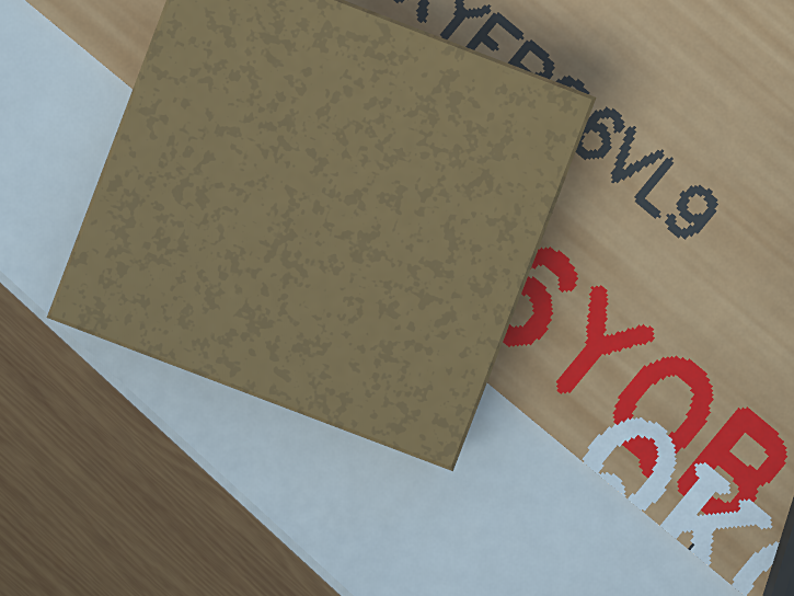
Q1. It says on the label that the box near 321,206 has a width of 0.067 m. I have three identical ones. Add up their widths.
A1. Going by the figure you gave, it's 0.201 m.

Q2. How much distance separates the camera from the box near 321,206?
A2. It's 0.319 m away.

